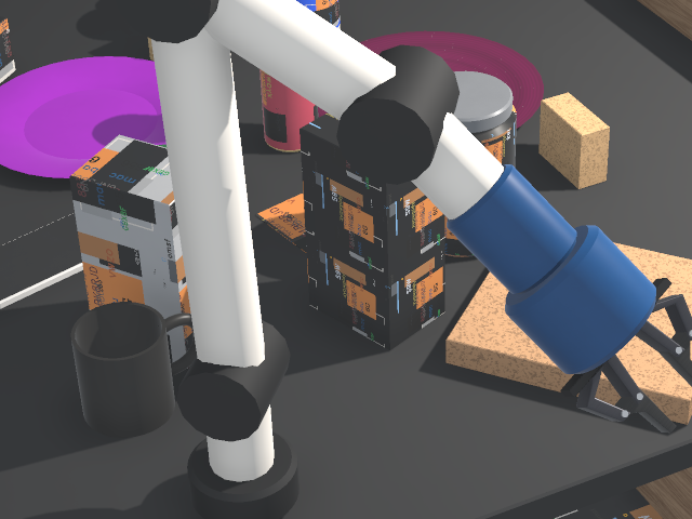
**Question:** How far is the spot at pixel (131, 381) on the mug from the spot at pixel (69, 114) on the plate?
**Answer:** 49.6cm

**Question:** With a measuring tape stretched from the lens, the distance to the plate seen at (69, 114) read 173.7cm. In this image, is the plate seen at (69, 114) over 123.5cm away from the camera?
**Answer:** yep

